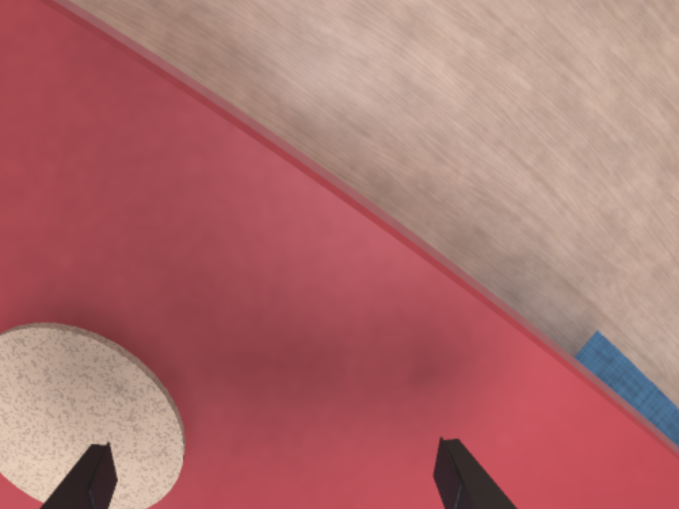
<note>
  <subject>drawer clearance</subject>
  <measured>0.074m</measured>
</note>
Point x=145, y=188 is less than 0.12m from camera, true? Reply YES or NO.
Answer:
NO
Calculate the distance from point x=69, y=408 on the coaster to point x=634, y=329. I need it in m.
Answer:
~1.03m
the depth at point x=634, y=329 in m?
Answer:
~0.95m
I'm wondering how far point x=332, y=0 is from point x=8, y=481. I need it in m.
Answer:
~0.71m
